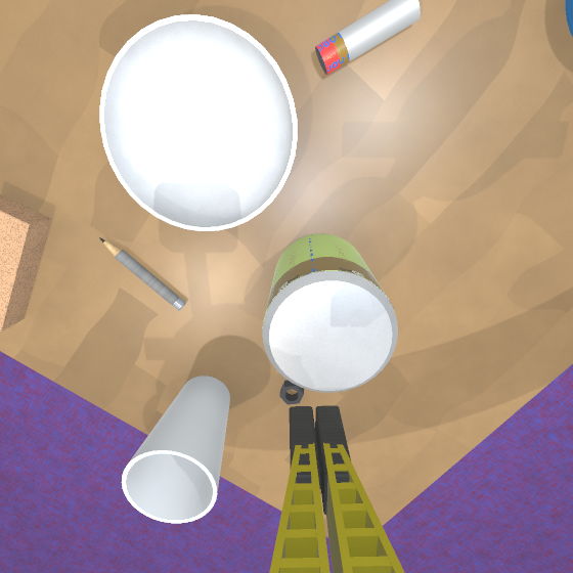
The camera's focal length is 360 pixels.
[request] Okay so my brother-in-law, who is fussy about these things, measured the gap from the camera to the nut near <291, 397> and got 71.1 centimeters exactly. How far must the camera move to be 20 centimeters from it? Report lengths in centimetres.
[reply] 51.1
